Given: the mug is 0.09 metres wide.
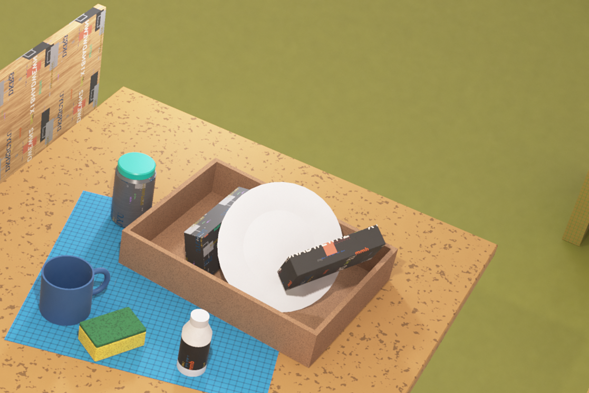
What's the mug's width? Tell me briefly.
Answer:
0.09 metres
